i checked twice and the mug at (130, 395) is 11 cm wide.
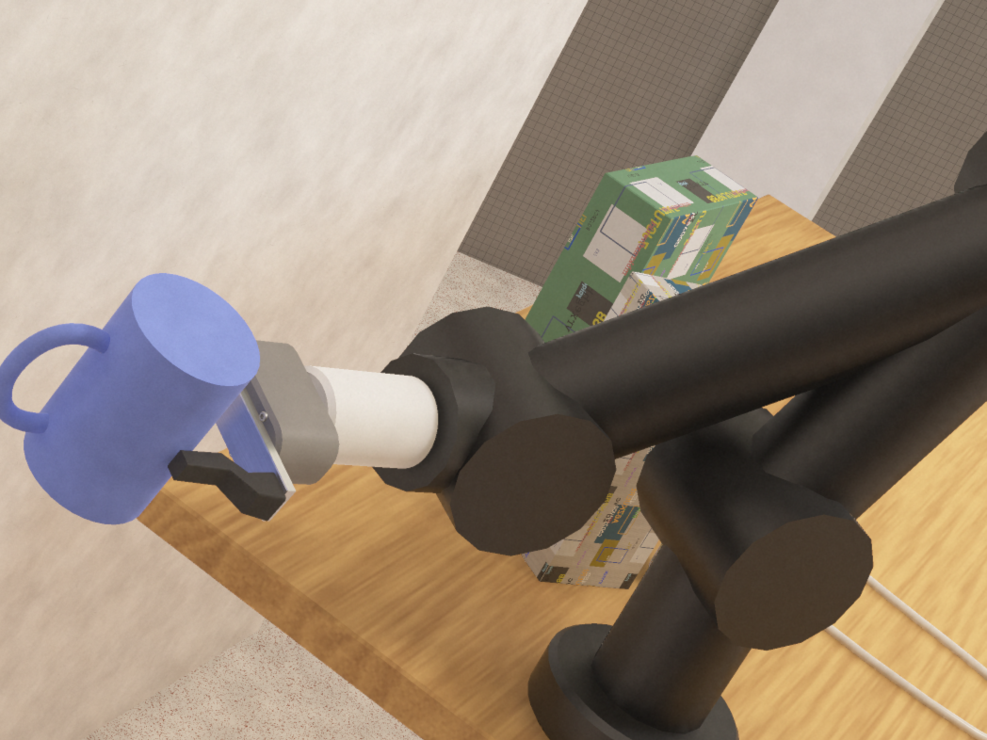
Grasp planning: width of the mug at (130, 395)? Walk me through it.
Real span ≈ 11.0 cm, as given
So the width is 11.0 cm.
